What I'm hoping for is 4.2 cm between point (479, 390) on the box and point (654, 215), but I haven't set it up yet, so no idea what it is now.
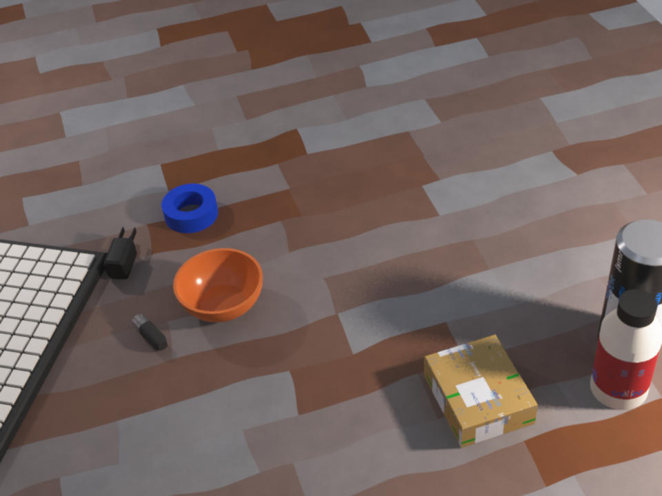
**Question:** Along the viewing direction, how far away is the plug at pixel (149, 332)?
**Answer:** 92.8 cm.

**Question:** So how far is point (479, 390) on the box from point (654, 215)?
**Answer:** 31.2 cm.

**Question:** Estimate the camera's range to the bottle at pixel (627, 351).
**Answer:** 79.6 cm.

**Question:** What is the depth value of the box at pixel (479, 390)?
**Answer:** 83.8 cm.

